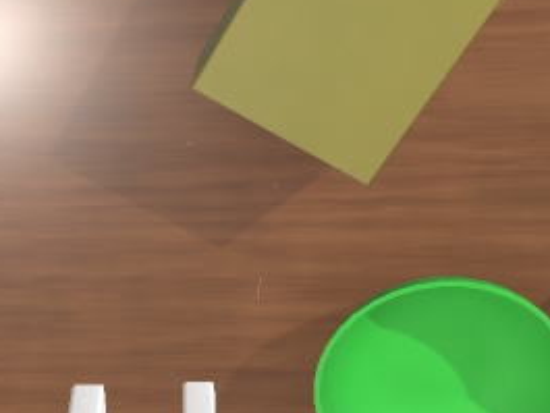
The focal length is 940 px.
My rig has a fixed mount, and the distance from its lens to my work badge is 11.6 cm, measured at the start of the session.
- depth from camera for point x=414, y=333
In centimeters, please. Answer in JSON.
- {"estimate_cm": 50.2}
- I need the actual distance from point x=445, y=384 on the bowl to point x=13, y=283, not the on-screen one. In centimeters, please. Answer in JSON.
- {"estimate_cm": 23.8}
